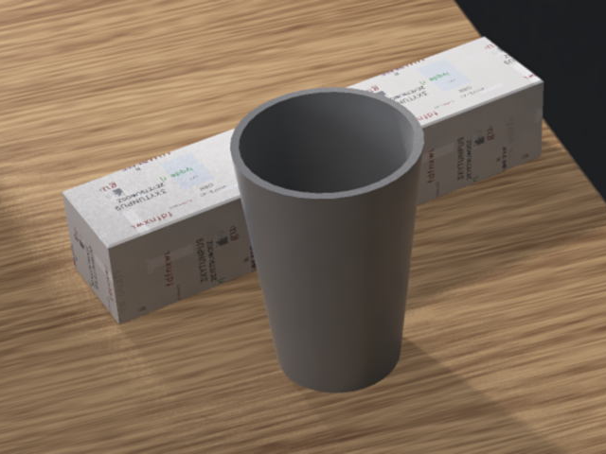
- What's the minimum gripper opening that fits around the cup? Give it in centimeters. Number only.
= 5.7
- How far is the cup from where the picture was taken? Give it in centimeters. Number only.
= 59.5
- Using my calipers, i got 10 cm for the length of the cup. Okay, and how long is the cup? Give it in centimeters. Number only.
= 10
